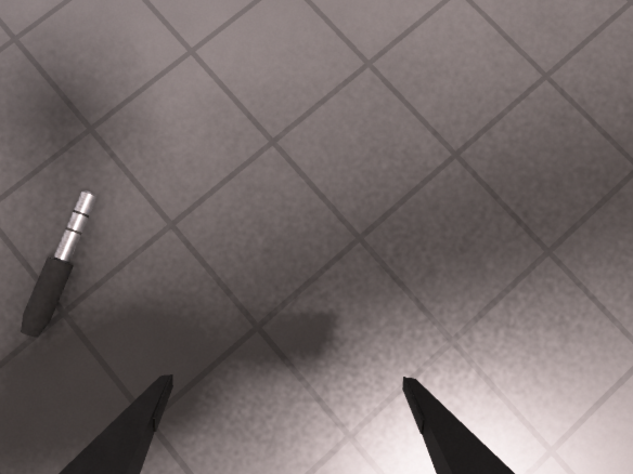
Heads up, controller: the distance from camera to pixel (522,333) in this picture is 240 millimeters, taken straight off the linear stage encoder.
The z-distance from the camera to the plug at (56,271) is 224 millimeters.
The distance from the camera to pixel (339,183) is 248 millimeters.
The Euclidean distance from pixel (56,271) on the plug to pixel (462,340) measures 179 millimeters.
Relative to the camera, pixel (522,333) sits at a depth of 240 millimeters.
